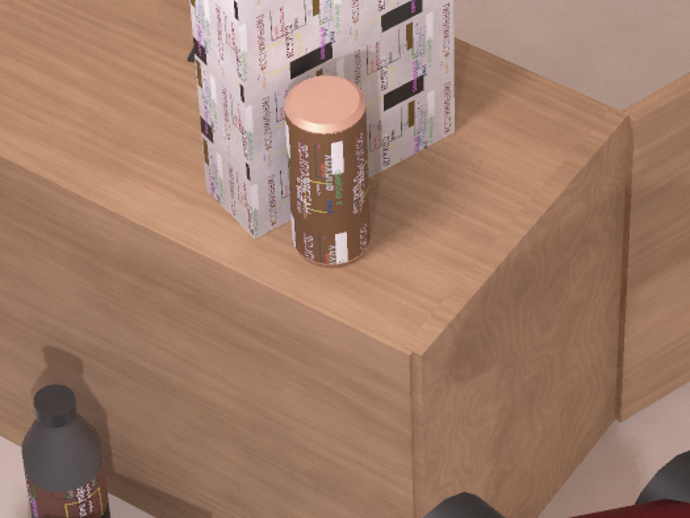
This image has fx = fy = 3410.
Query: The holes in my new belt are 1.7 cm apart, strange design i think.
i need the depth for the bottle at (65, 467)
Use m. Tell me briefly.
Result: About 2.45 m.
